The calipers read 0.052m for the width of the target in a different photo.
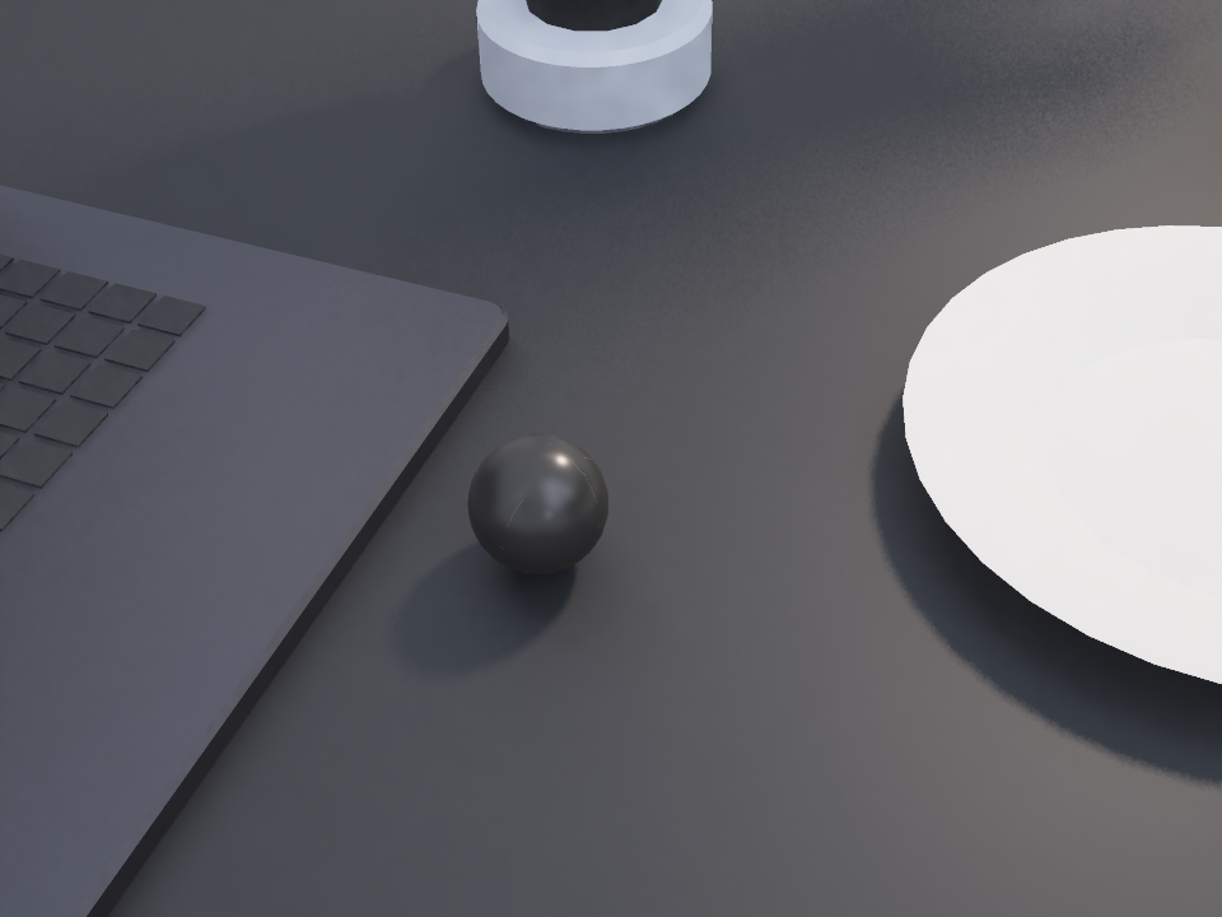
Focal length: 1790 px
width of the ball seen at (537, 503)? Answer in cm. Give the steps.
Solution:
Depth: about 49.7 cm
Edges: (489, 454), (588, 553)
Size in the image = sqrt((588 - 489)^2 + (553 - 454)^2) = 140 px
Real size = depth * size in the image / focal length = 49.7 * 140 / 1790 = 3.9 cm
